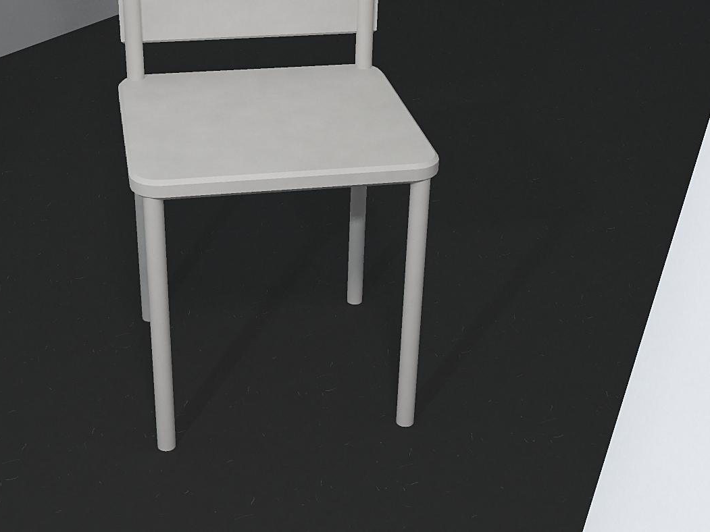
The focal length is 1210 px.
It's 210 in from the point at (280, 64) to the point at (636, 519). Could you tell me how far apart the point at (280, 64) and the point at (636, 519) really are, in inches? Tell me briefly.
According to the information above, 210 in.
